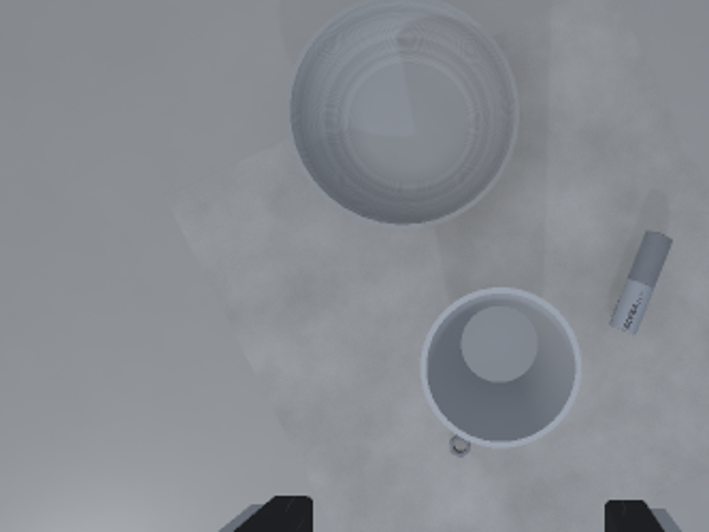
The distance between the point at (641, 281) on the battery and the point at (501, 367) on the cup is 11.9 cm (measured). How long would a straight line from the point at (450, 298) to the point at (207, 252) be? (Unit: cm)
approx. 18.1 cm
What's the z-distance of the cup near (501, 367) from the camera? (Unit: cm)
approx. 49.7 cm
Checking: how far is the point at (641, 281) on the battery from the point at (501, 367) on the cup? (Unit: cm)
11.9 cm
